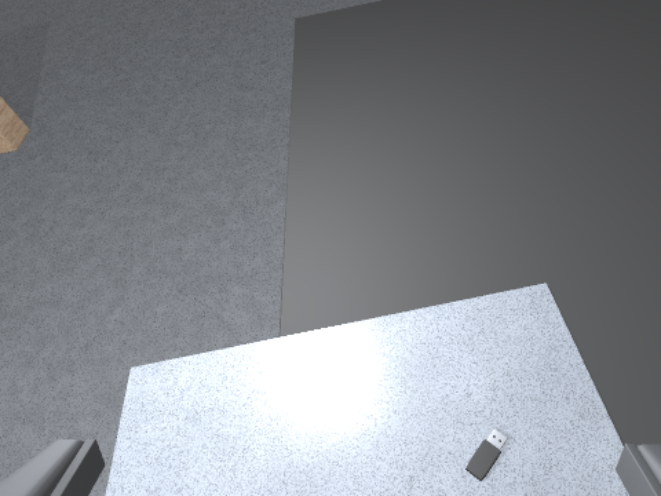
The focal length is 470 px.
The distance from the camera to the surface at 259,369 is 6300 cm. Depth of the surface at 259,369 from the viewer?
I think there's been a mix-up: it looks like 46.3 cm, not 6300 cm.
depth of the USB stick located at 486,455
I'd estimate 36.2 cm.
